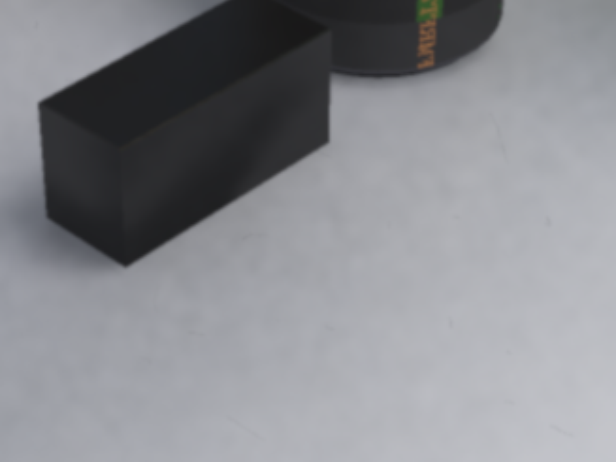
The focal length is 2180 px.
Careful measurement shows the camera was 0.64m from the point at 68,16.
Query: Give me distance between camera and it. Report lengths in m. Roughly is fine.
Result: 0.64
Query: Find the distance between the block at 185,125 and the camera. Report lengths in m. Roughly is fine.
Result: 0.54
